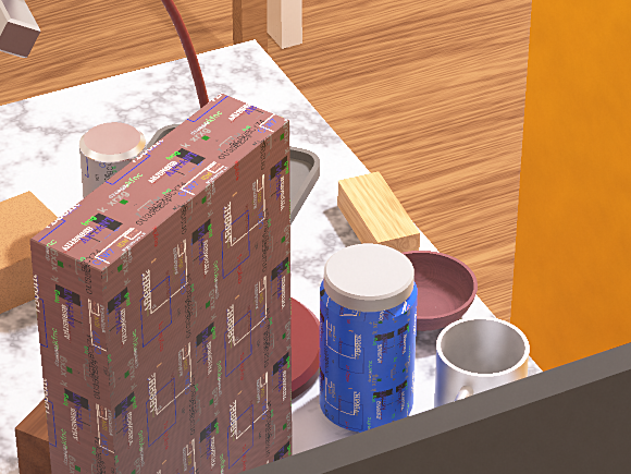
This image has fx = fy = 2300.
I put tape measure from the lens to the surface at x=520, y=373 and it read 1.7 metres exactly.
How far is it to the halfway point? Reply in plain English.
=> That comes to 0.85 metres.
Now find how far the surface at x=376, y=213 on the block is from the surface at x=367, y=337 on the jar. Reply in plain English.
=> I get 0.26 metres.
